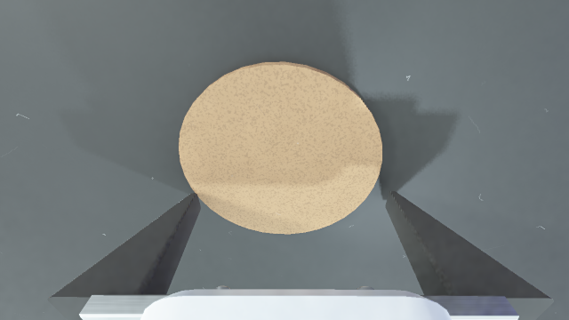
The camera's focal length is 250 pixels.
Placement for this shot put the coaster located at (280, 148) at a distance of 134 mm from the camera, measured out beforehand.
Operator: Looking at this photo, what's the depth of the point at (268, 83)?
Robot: 115 mm.
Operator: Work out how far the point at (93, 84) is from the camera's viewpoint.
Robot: 124 mm.
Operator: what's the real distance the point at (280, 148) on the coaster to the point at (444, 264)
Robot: 91 mm.
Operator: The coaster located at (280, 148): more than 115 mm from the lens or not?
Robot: Yes.
